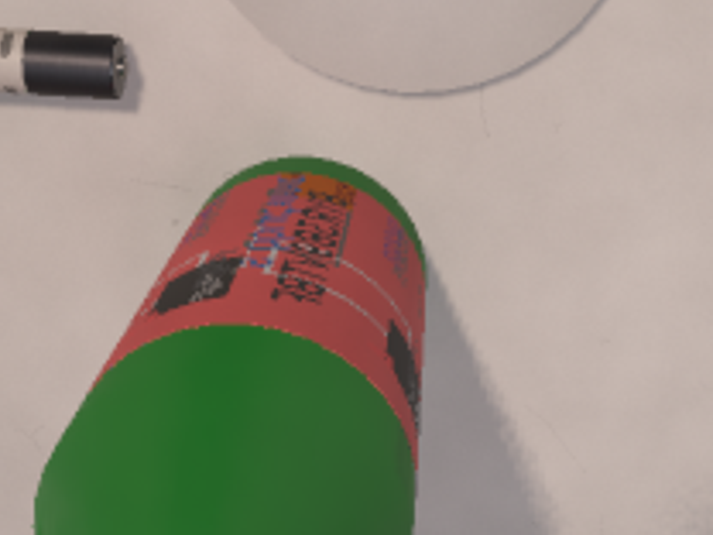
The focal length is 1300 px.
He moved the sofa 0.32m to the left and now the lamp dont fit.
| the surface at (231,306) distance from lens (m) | 0.22 |
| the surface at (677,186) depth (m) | 0.31 |
